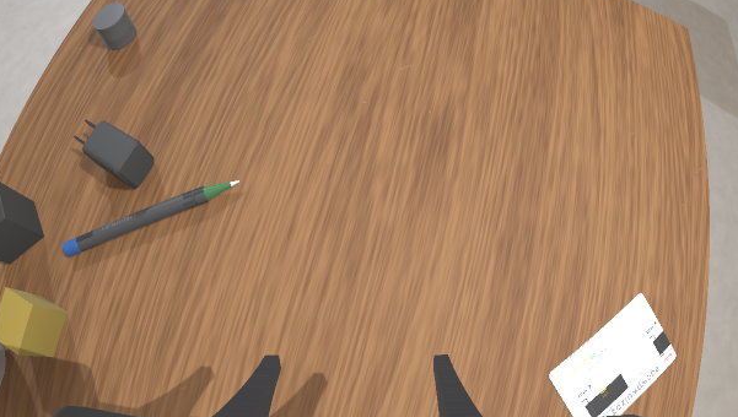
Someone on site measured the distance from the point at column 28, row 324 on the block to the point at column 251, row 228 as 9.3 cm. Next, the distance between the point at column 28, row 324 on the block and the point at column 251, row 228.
It comes to 9.3 cm.
